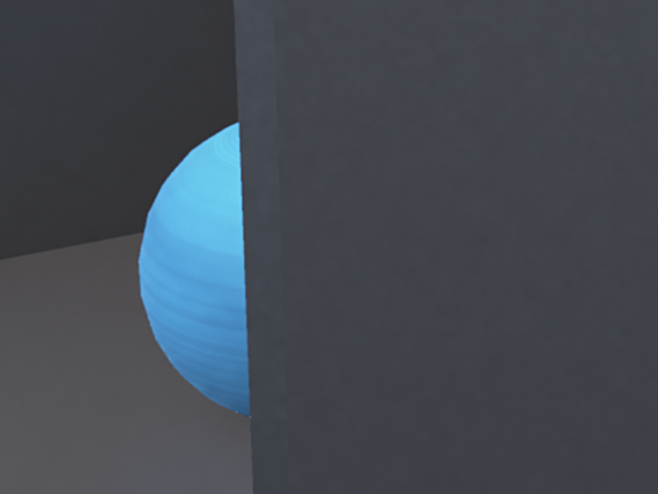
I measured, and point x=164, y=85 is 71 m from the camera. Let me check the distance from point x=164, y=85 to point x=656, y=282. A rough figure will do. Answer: 30 cm
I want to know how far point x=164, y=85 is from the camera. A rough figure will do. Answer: That 71 m doesn't fit this picture. I'd estimate 71 cm.
